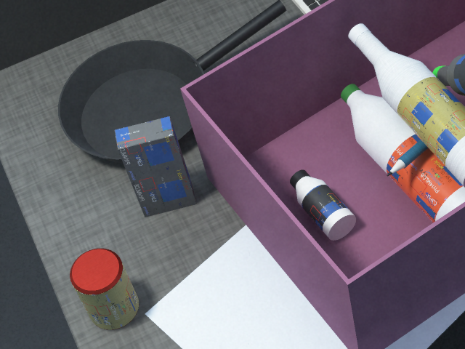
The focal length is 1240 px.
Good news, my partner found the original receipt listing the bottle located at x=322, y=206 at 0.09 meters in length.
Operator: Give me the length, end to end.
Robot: 0.09 meters.
